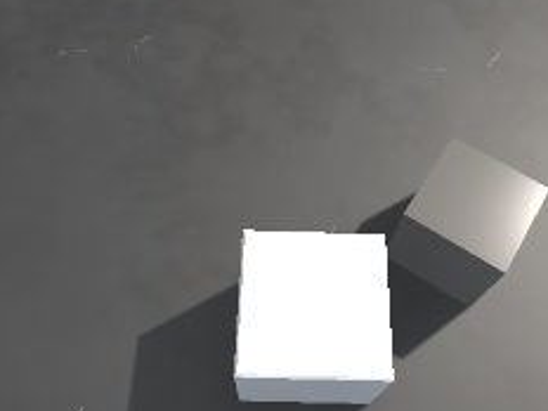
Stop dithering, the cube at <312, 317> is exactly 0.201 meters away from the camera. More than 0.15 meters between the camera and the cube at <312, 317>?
Yep.
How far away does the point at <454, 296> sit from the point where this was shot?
0.257 meters.
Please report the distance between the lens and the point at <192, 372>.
0.244 meters.
